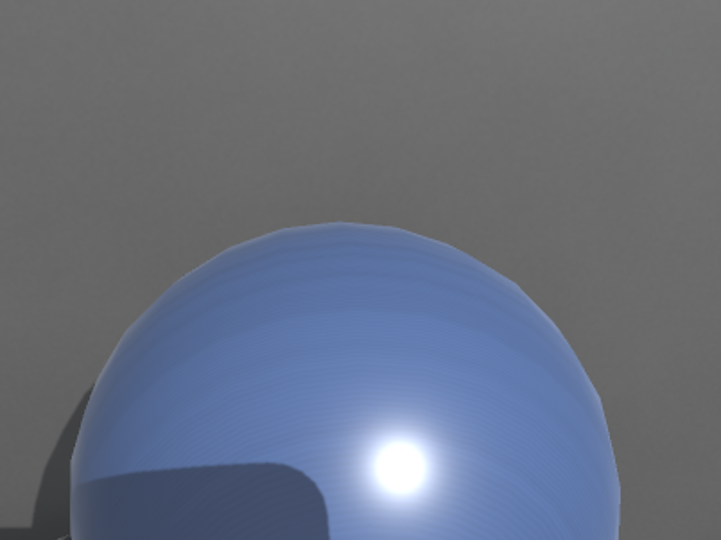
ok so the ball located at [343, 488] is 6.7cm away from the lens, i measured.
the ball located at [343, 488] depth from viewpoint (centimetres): 6.7
